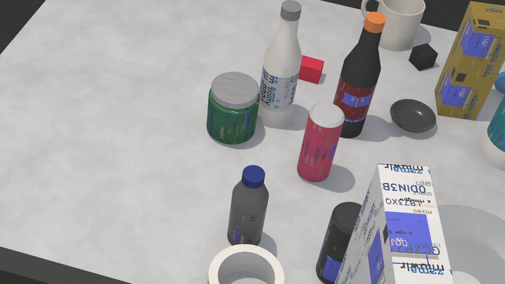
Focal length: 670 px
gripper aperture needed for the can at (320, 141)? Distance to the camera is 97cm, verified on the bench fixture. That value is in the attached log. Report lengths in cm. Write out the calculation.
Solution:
Distance from the camera ~ 97.0 cm (given)
Edge pixels: (303, 138), (336, 146)
Size in the image = sqrt((336 - 303)**2 + (146 - 138)**2) = 34 px
True size = distance from the camera * size in the image / focal length = 97.0 * 34 / 670 = 4.9 cm
